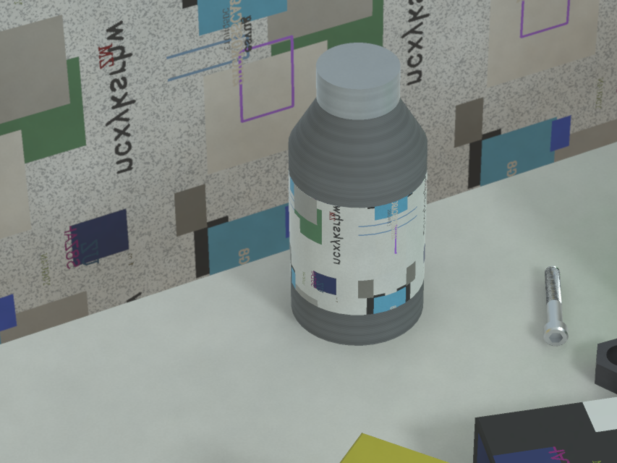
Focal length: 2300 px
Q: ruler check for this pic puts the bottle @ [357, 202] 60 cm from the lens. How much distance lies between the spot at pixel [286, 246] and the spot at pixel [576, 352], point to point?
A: Approx. 35.8 cm
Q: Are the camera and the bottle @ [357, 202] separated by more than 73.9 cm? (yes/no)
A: No
